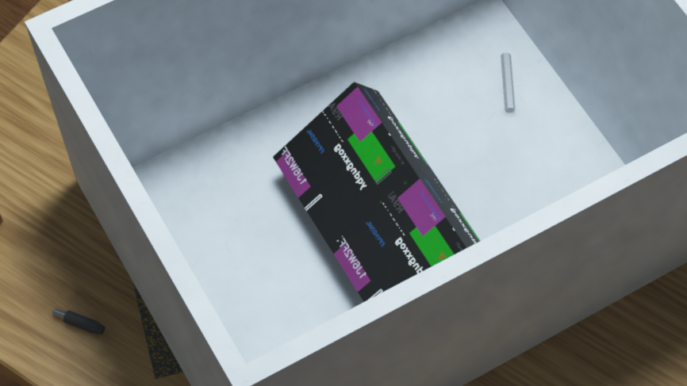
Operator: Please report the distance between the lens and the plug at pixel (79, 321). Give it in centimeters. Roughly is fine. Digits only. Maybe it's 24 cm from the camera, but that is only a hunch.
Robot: 112
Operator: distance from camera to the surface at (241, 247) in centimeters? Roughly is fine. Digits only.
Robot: 115
